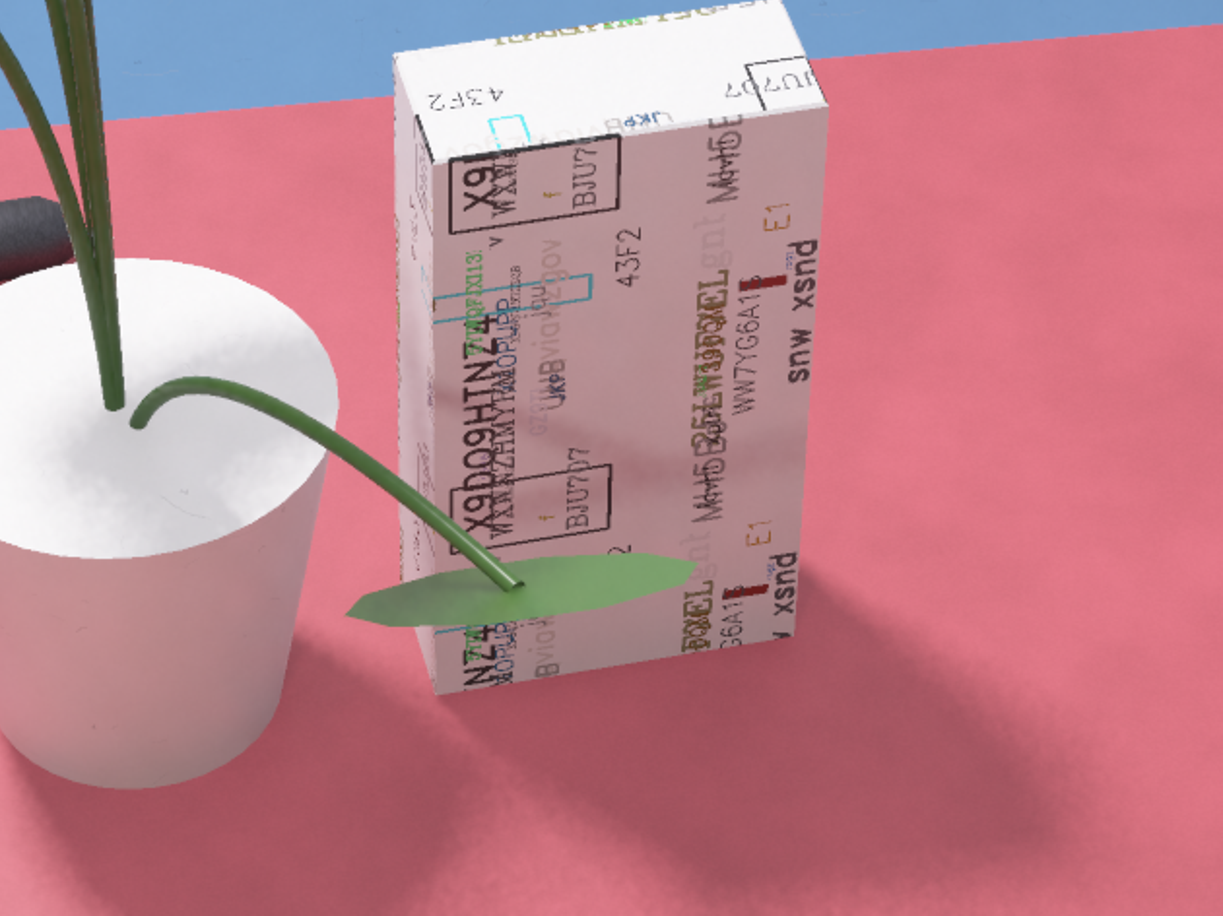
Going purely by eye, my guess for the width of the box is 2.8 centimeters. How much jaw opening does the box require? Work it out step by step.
Depth ≈ 108.1 cm
Opposite edges: (399, 349), (812, 343)
Apparent size = √((812 - 399)² + (349 - 343)²) = 413 px
Focal length ≈ 4810 px
Real size = depth · apparent size / focal length = 108.1 · 413 / 4810 = 9.3 cm
